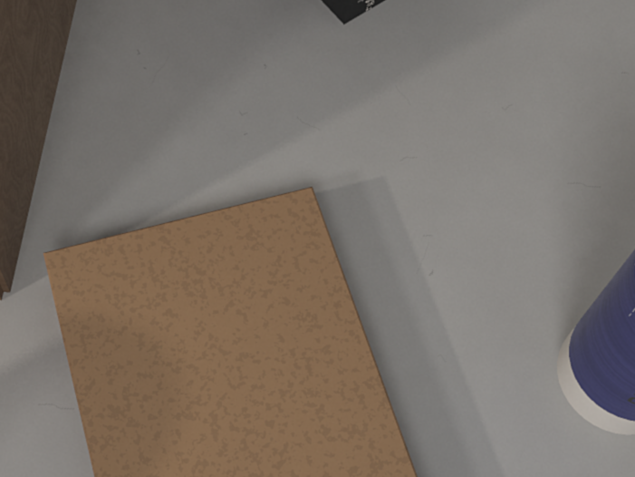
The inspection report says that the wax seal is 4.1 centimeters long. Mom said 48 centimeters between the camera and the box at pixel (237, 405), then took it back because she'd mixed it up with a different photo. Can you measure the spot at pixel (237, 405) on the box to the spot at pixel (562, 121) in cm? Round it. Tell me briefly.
~18 centimeters

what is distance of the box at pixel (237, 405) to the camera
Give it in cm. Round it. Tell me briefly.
The camera is 35 centimeters from the box at pixel (237, 405).

